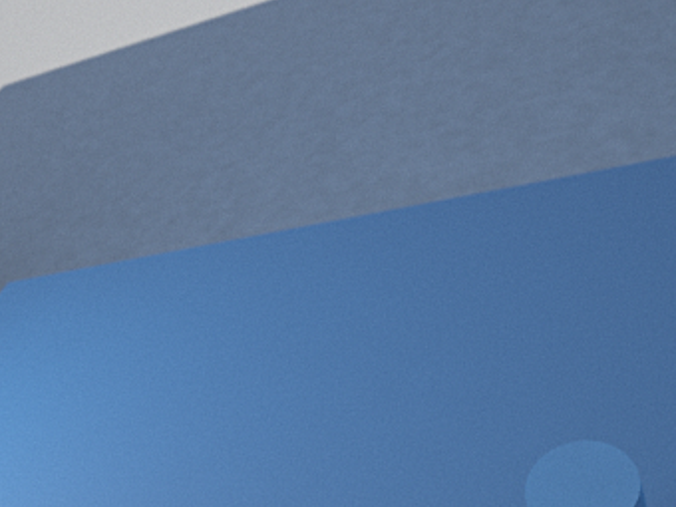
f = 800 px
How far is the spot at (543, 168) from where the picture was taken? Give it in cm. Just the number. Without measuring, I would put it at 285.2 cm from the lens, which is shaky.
241.8
